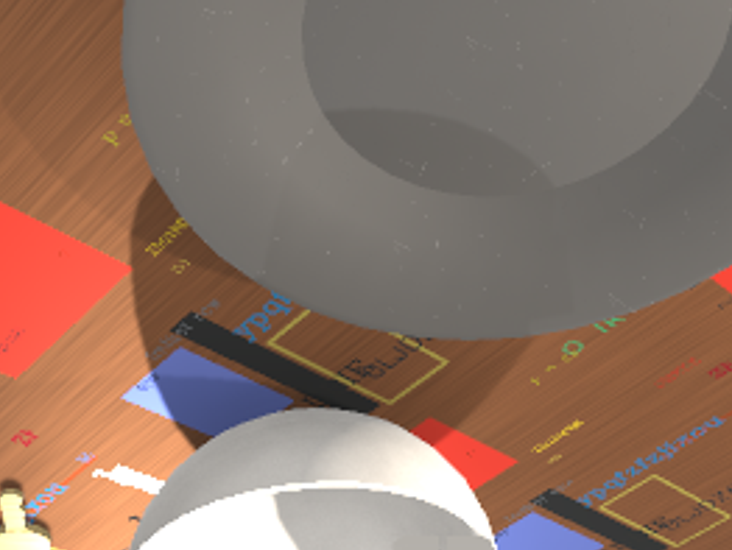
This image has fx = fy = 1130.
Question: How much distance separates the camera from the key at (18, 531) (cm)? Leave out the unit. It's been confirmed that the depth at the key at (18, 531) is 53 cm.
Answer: 53

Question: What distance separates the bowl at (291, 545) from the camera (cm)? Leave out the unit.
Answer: 54

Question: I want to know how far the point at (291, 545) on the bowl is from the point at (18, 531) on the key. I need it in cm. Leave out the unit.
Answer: 12

